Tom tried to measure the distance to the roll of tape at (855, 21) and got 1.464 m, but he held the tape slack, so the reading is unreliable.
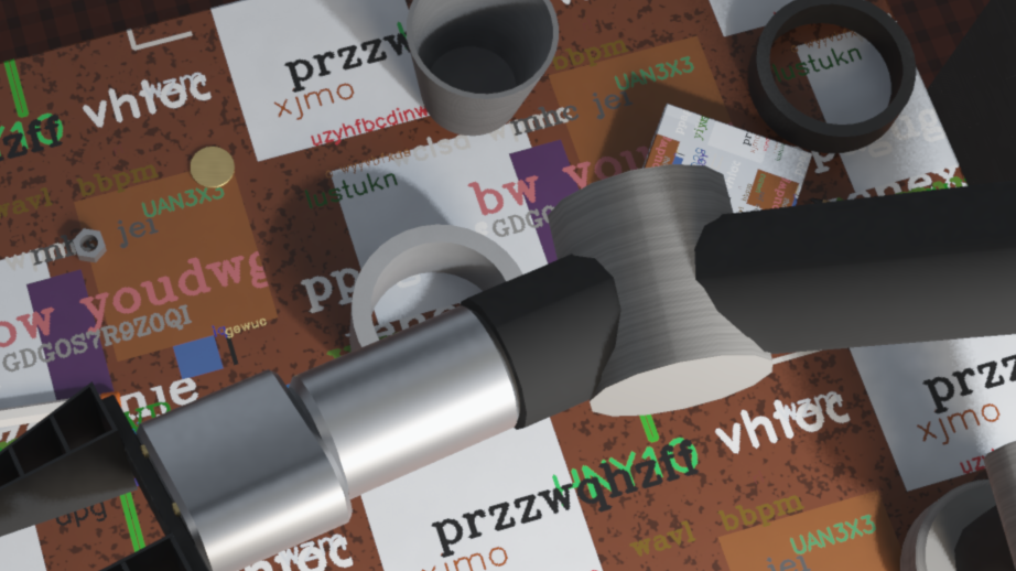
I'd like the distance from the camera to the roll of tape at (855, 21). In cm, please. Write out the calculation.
True size ~ 9.0 cm
Endpoints: (760, 37), (903, 109)
Apparent size = sqrt((903 - 760)**2 + (109 - 37)**2) = 160 px
Focal length ~ 1960 px
Distance from the camera = focal length * true size / apparent size = 1960 * 9.0 / 160 = 110.2 cm
